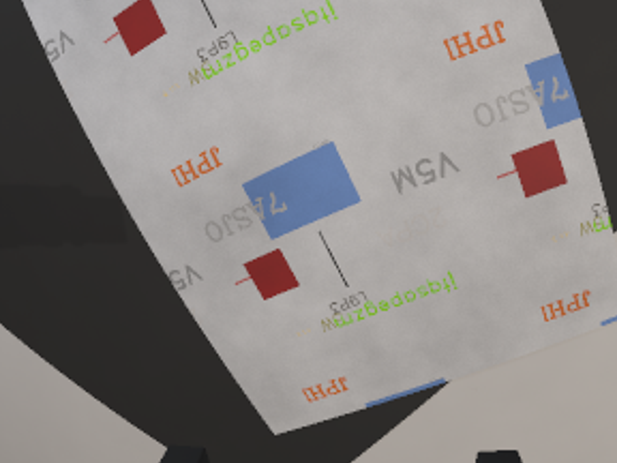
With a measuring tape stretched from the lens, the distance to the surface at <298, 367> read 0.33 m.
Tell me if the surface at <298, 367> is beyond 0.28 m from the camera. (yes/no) Yes
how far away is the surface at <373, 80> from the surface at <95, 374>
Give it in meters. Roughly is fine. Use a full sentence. The 3D distance between the surface at <95, 374> and the surface at <373, 80> comes to 0.29 m.
